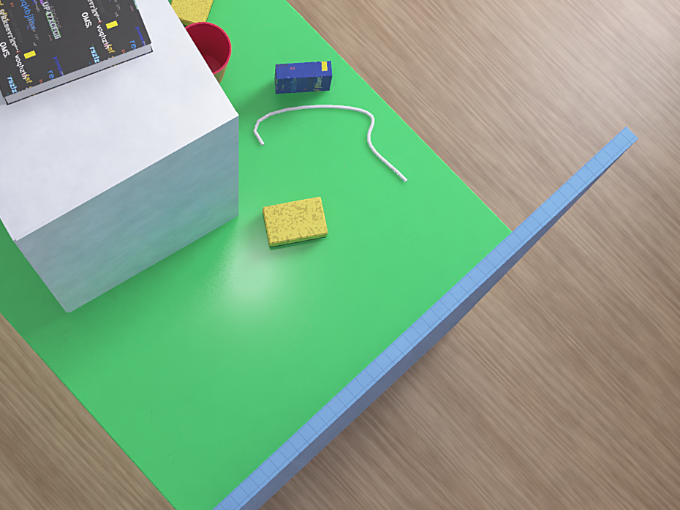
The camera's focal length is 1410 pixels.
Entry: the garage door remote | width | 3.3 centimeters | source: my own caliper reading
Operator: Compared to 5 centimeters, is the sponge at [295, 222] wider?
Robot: yes
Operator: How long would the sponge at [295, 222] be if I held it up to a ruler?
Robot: 9 centimeters
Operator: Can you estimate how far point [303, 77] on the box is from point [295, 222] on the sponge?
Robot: 23 centimeters
